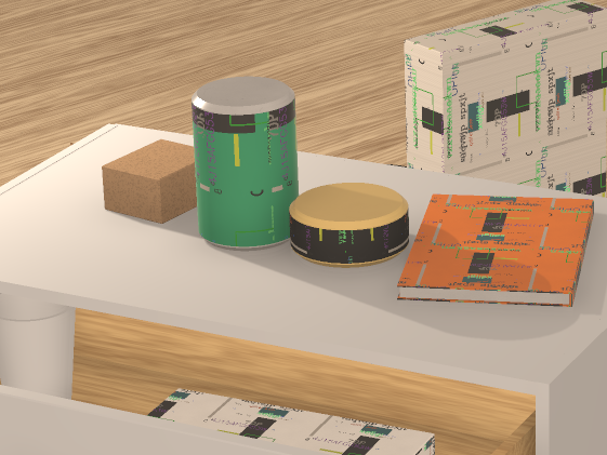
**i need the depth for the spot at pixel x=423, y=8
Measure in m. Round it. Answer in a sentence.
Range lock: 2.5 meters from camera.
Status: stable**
I'll go with the given 2.5 meters.

